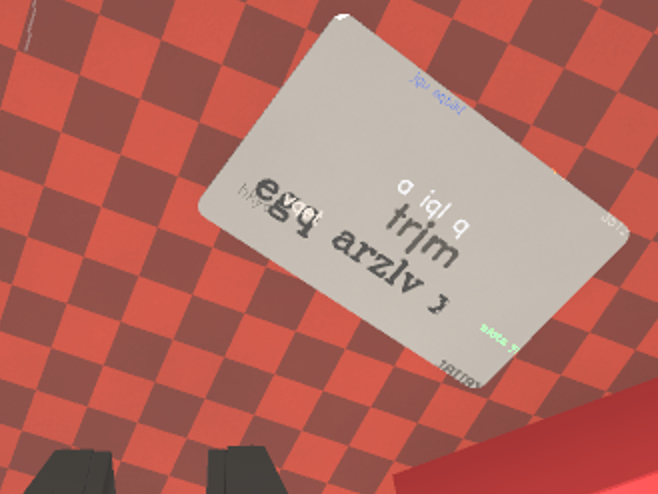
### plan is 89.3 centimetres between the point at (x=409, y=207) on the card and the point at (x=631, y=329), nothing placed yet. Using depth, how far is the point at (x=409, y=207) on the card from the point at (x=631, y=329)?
around 6.6 centimetres

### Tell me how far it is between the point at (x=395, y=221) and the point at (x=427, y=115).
around 2.5 centimetres

